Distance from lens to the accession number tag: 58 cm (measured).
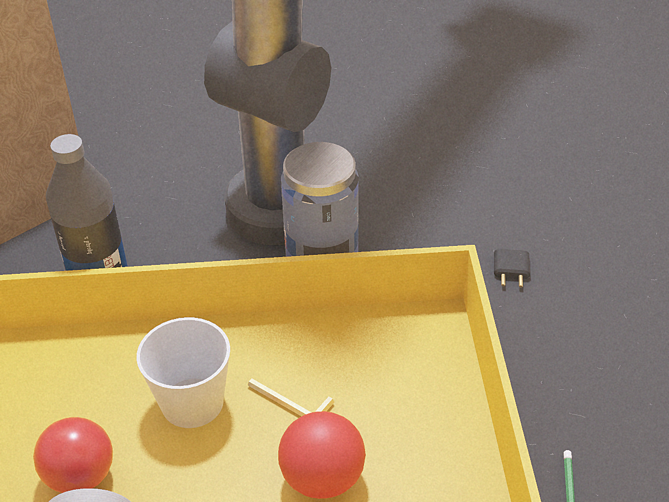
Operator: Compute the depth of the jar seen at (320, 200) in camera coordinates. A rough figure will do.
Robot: around 103 cm
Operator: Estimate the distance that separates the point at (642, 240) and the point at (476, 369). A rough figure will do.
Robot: around 28 cm
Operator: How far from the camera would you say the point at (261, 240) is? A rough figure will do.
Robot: around 116 cm
